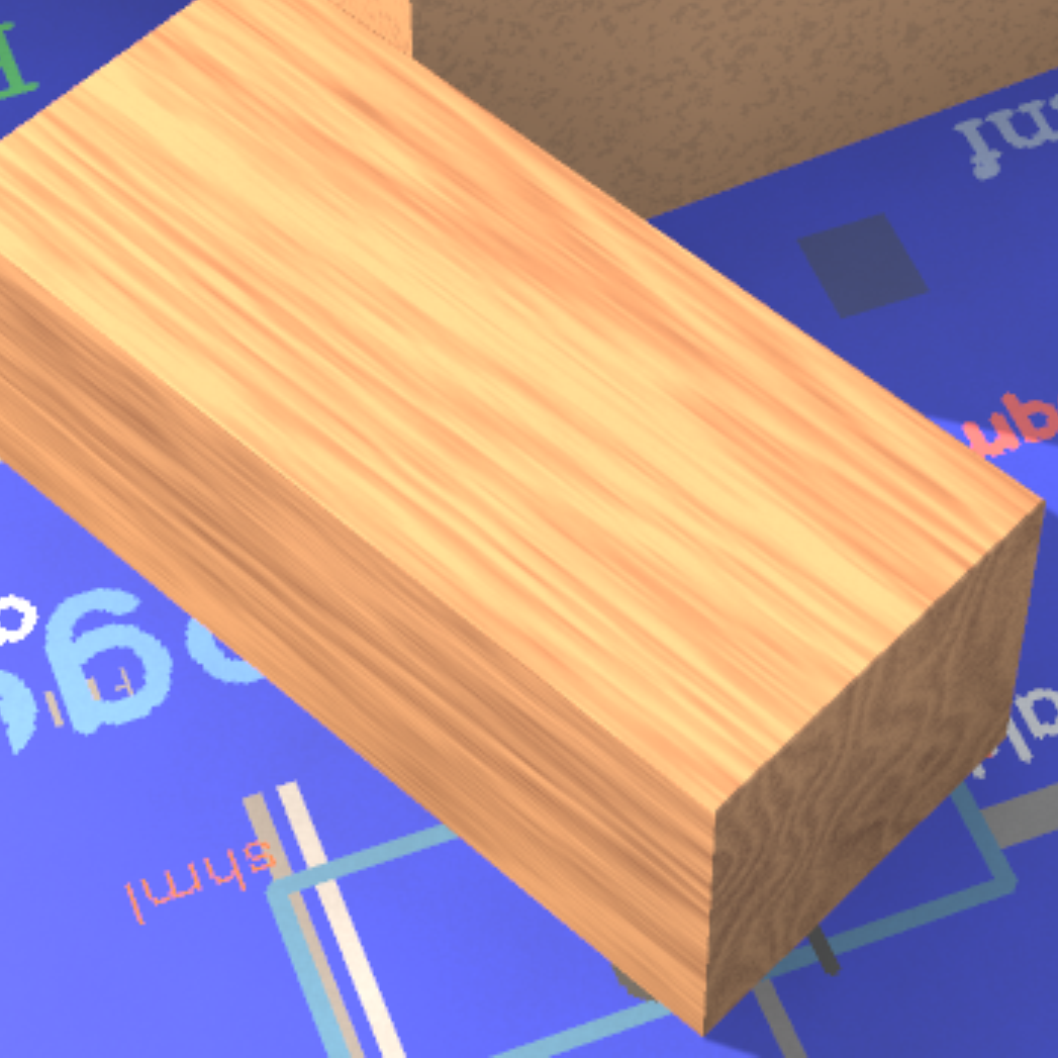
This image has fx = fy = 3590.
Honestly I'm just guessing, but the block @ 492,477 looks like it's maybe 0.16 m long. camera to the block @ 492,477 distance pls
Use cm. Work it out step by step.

Actual size: about 13.9 cm
Endpoints: (58, 97), (928, 814)
Size in pixels = sqrt((928 - 58)^2 + (814 - 97)^2) = 1127 px
Distance = focal length * actual size / size in pixels = 3590 * 13.9 / 1127 = 44.3 cm
